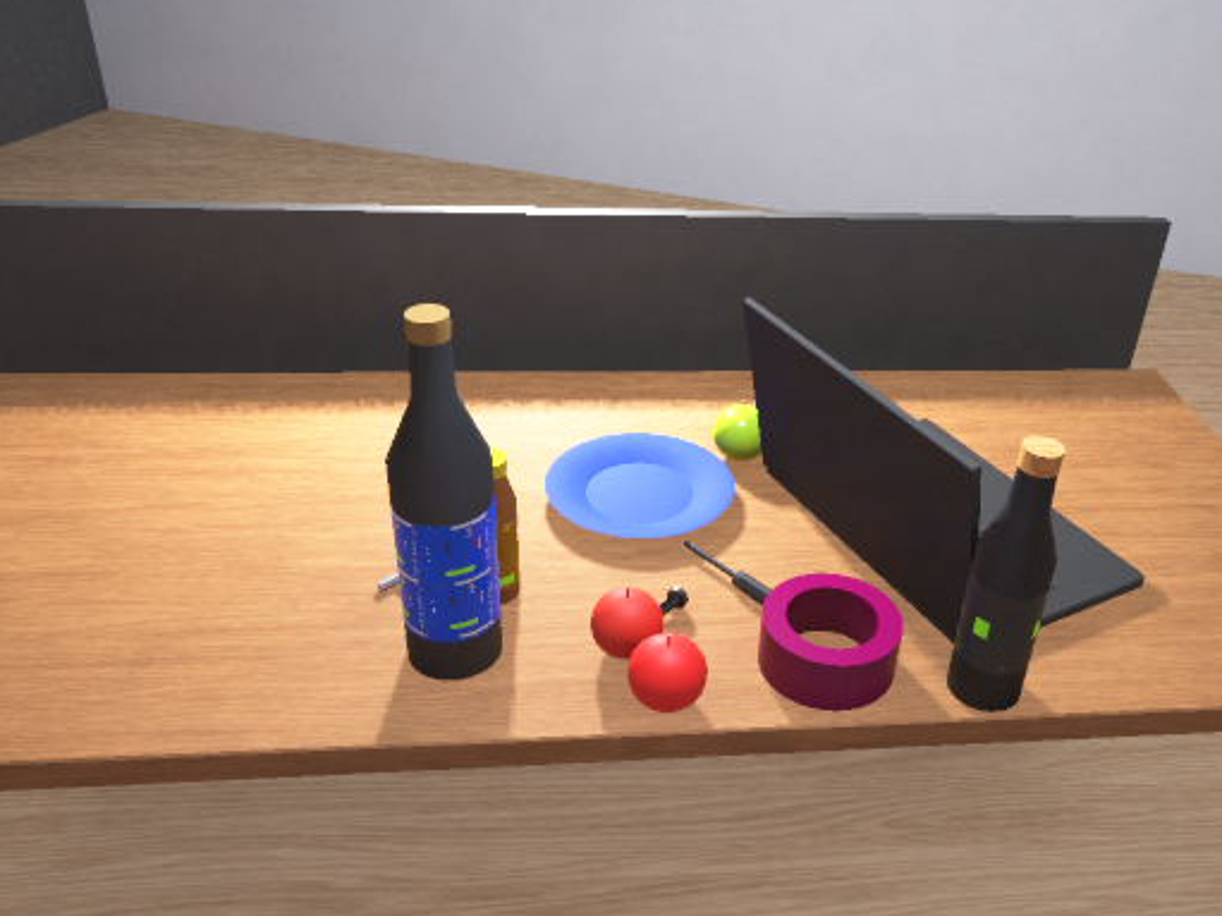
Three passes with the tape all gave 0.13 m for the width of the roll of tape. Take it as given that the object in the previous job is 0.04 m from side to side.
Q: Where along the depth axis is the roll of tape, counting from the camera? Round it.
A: 1.05 m.
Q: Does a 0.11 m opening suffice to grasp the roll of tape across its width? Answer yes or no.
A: No.
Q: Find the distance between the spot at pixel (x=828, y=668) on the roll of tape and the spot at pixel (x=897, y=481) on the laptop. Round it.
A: 0.2 m.
